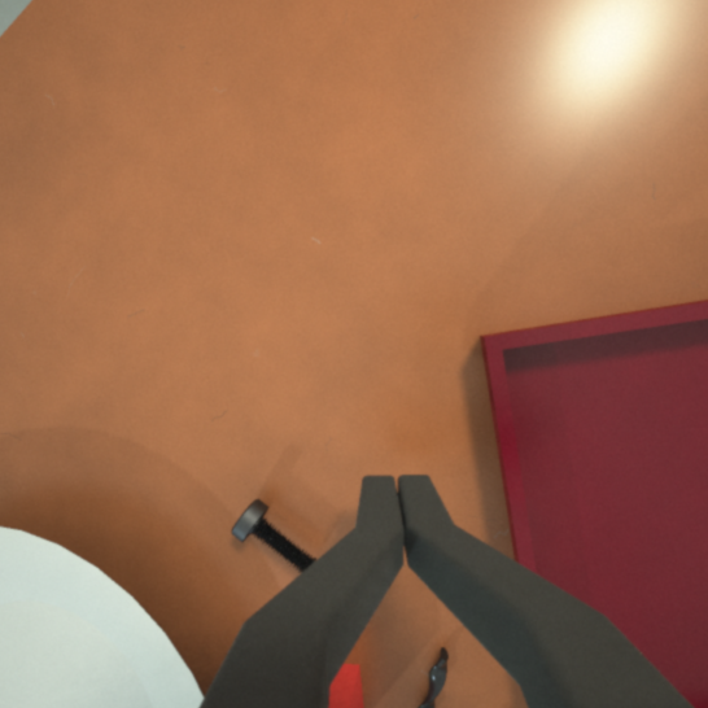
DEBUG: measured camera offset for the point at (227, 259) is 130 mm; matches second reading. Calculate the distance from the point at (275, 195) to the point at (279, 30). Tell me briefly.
The distance from the point at (275, 195) to the point at (279, 30) is 46 mm.
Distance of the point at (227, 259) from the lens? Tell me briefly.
In camera coordinates, the point at (227, 259) has a depth of 130 mm.
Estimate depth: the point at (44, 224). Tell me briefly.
The camera sees the point at (44, 224) at a depth of 143 mm.
